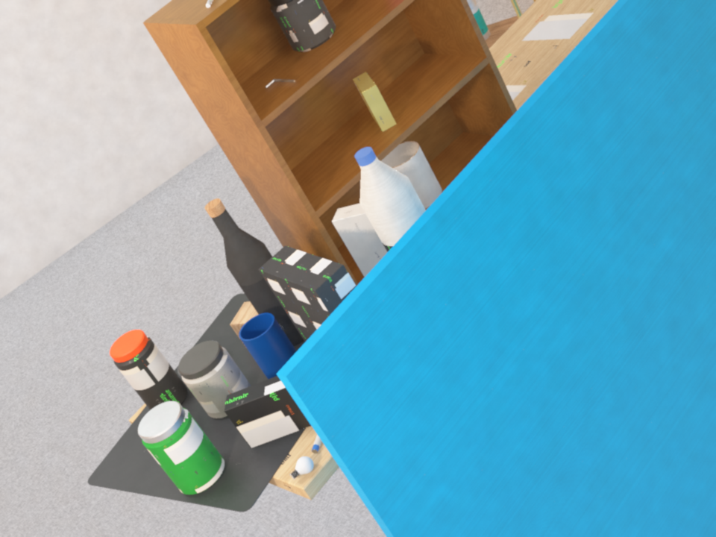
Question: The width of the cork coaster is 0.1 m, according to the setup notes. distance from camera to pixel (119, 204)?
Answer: 5.38 m

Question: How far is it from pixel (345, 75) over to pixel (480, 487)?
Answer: 0.85 m

